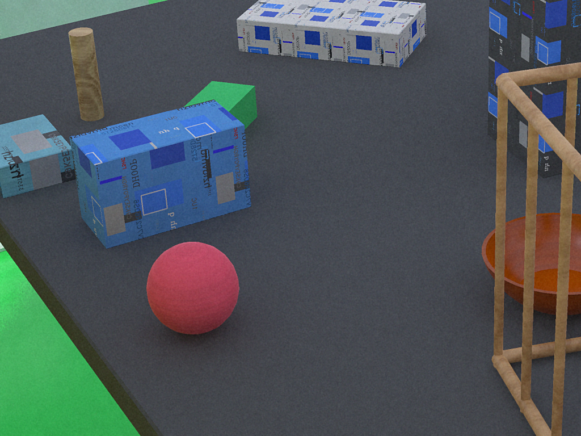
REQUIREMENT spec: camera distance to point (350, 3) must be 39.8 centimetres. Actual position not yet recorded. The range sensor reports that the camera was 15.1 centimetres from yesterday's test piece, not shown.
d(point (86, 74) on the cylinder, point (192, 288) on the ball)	41.9 centimetres.
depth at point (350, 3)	147 centimetres.
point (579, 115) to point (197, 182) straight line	32.8 centimetres.
